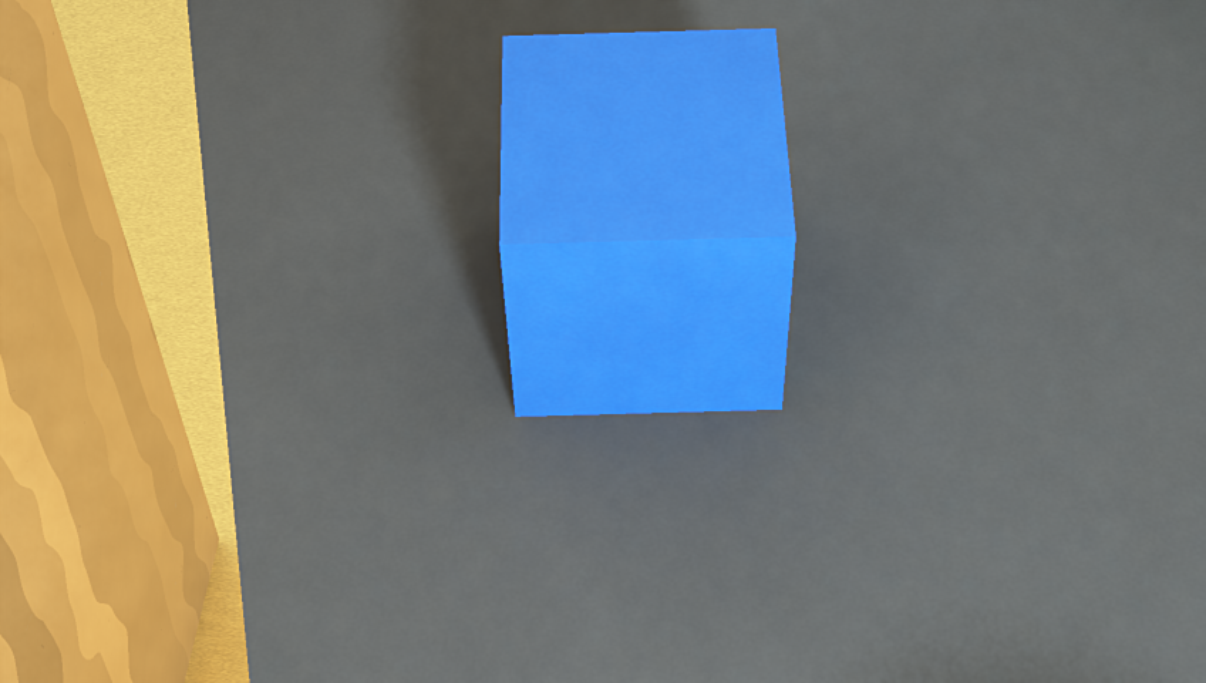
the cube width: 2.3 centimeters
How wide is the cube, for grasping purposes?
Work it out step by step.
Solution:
Real size ≈ 2.3 cm (given)
So the width is 2.3 cm.
